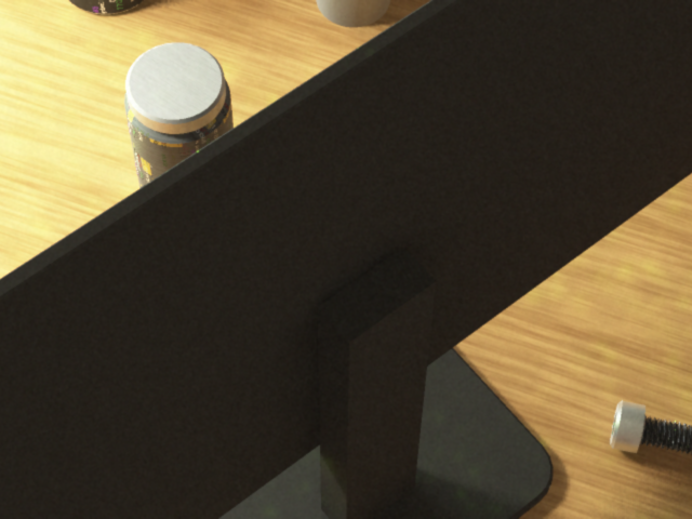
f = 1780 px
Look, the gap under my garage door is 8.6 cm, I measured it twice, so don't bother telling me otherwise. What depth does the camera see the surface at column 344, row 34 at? 129.7 cm
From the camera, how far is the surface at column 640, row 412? 111.7 cm
